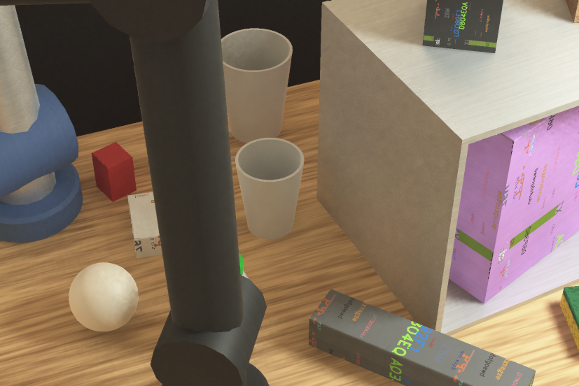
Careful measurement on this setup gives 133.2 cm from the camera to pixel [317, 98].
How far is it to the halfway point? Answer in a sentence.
Going by the figure you gave, it's 66.6 cm.
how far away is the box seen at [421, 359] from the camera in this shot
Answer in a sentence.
That's 97.7 cm.
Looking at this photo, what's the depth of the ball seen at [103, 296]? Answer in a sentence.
That's 100.5 cm.
